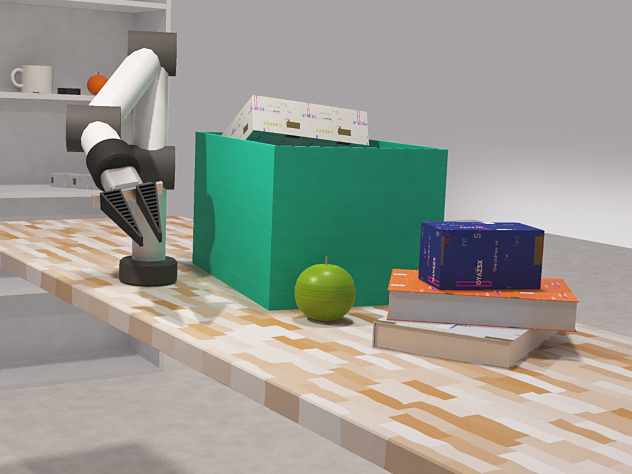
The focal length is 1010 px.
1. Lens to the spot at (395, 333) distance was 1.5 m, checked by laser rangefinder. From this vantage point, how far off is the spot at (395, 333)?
1.5 m
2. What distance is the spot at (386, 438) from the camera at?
1.118 m
